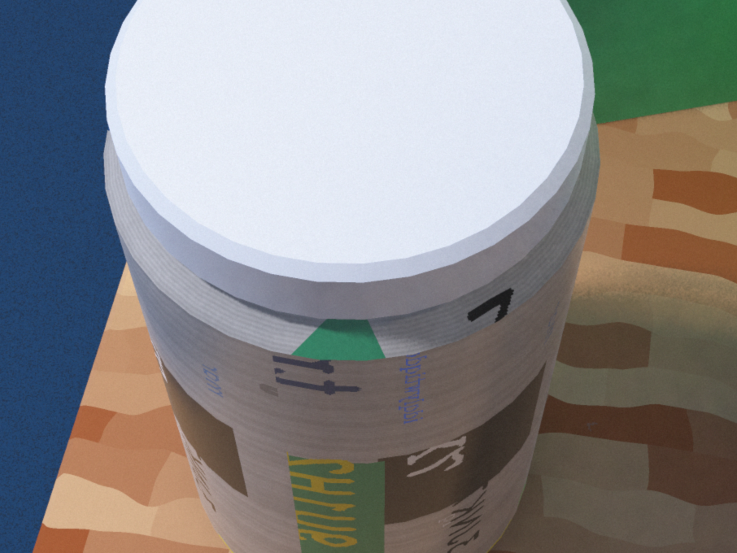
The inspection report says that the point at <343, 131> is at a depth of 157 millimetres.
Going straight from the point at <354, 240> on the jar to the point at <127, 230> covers 34 millimetres.
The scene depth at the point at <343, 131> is 157 millimetres.
